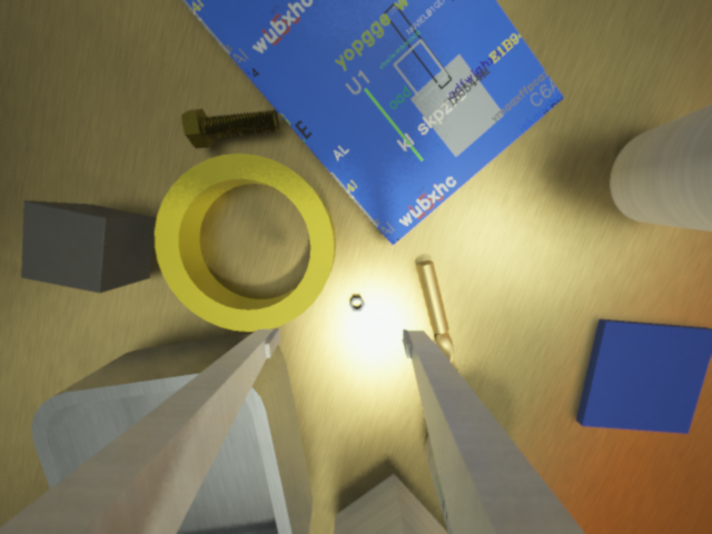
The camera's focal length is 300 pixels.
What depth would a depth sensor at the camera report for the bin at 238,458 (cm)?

about 22 cm

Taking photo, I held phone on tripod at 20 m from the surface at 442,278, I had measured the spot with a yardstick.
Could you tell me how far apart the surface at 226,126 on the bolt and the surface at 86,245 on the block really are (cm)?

about 10 cm

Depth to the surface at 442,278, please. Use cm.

That 20 m doesn't fit this picture. I'd estimate 20 cm.

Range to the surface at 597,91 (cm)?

about 18 cm

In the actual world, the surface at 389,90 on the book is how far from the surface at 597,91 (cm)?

about 13 cm

